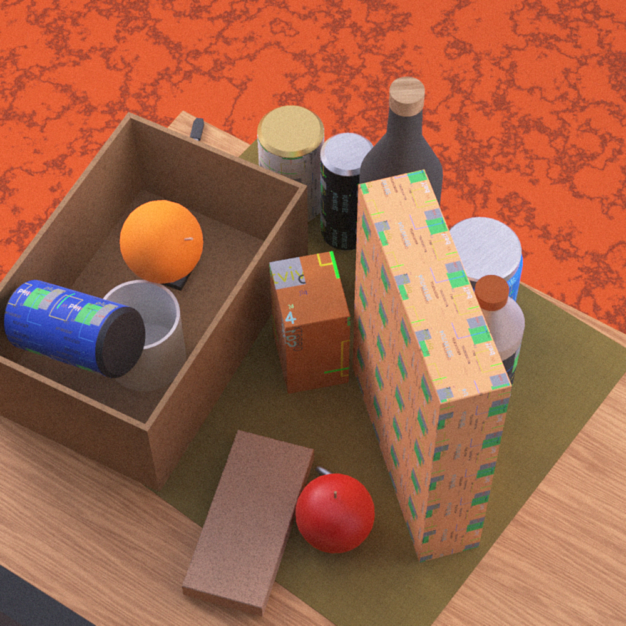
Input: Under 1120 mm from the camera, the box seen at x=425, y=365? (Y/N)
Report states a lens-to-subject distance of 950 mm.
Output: Y
